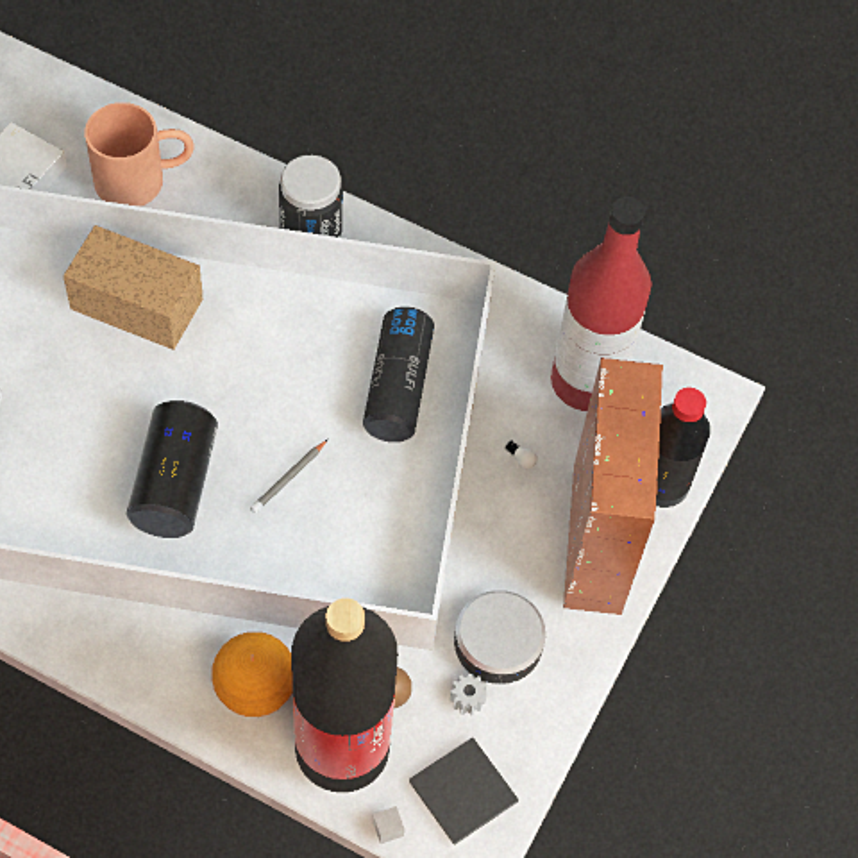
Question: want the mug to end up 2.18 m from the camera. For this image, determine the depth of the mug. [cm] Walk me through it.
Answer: Actual size ≈ 9.3 cm
Endpoints: (84, 132), (161, 176)
Apparent size = √((161 − 84)² + (176 − 132)²) = 89 px
Focal length ≈ 1890 px
Depth = focal length × actual size ÷ apparent size = 1890 × 9.3 ÷ 89 = 197.5 cm
